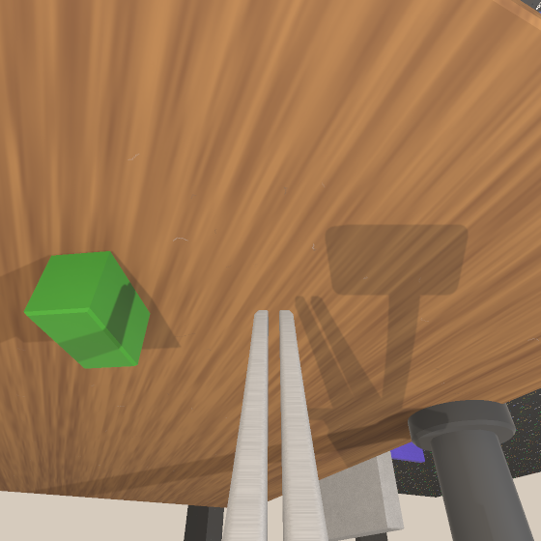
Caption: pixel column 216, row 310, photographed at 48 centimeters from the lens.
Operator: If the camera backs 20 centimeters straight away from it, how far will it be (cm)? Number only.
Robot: 68
